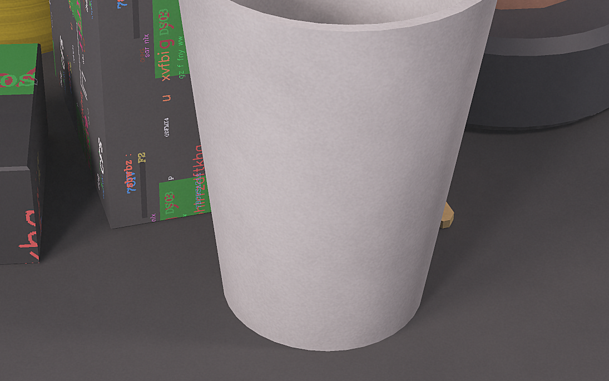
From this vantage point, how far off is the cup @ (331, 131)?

The camera is 0.337 meters from the cup @ (331, 131).

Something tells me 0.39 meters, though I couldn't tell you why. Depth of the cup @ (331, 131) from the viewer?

About 0.337 meters from the camera.

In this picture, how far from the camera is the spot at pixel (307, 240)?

Maybe 0.362 meters.

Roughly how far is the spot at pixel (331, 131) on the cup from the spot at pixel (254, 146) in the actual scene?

My estimate is 0.021 meters.

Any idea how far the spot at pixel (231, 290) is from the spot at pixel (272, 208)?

Looks like 0.044 meters.

